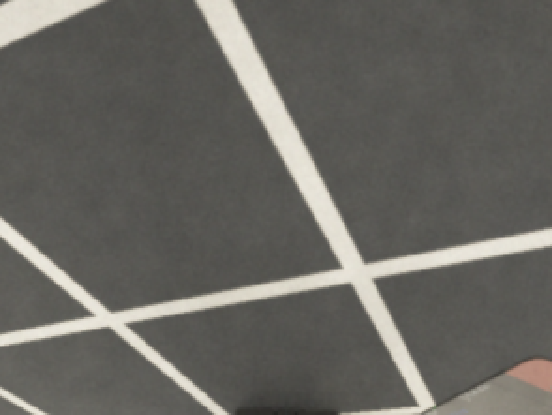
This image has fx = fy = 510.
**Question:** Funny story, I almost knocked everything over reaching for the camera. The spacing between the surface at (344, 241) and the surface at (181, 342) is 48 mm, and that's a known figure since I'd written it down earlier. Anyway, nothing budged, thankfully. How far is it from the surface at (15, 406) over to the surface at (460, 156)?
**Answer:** Straight line: 138 mm.

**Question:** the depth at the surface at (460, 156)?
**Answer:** 66 mm from the camera.

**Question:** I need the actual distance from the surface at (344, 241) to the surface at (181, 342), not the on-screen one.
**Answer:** It comes to 48 mm.

